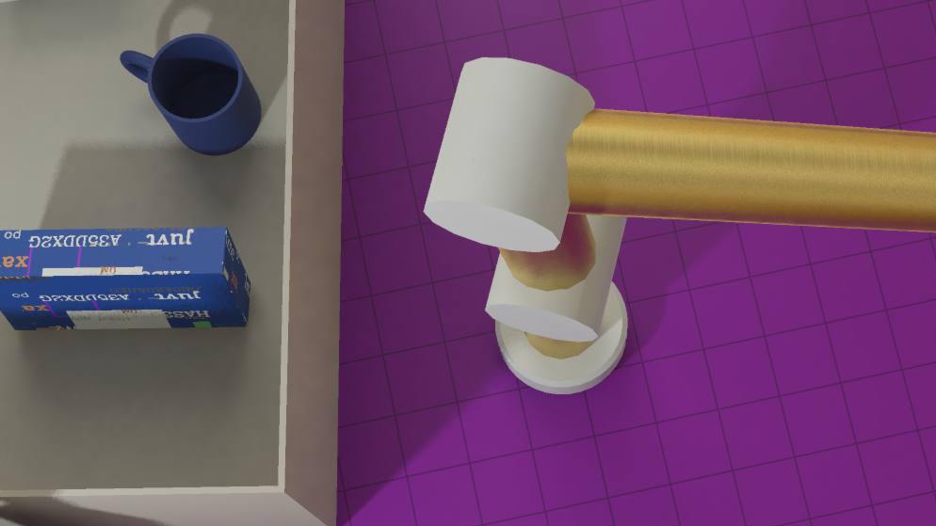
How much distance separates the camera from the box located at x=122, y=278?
1.25 m.
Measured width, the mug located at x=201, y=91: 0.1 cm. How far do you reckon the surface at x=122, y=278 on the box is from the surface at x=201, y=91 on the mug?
0.2 m.
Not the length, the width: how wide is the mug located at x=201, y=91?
Roughly 0.1 m. The 0.1 cm figure must have the wrong number or unit.
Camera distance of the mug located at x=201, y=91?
1.37 m.
